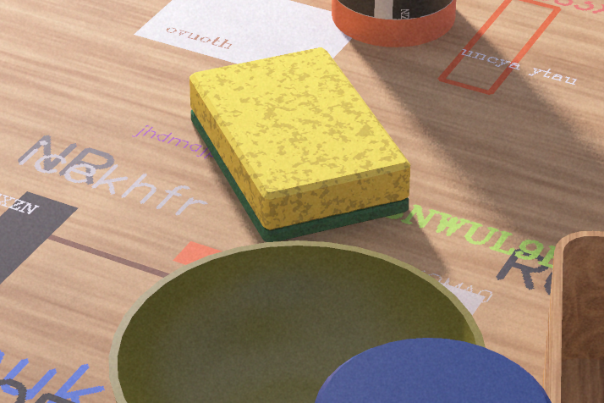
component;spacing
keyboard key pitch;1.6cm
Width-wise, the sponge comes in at 7.2cm.
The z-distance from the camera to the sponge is 84.1cm.
